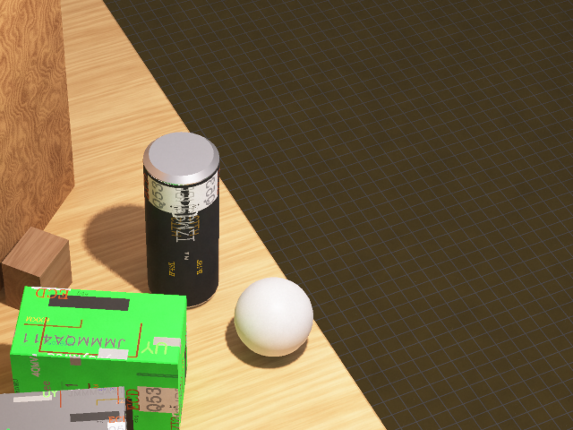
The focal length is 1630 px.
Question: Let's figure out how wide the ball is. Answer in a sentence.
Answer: The width across the ball works out to 5.5 cm.

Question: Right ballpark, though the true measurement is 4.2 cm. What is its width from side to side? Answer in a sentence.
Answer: Width-wise, the ball comes in at 4.2 cm.

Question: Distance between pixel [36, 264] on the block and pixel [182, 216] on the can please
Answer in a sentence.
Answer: As the crow flies, pixel [36, 264] on the block to pixel [182, 216] on the can is 9 cm.

